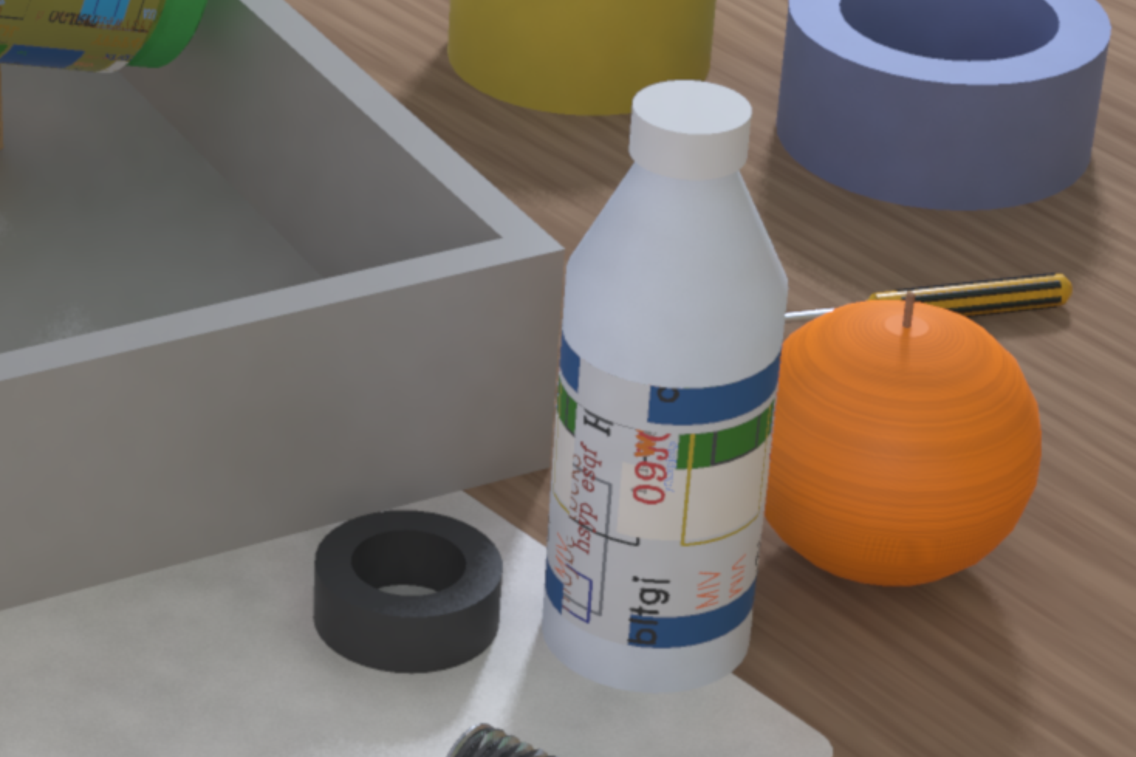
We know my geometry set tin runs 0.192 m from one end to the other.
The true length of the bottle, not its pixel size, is 0.169 m.
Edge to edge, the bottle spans 0.057 m.
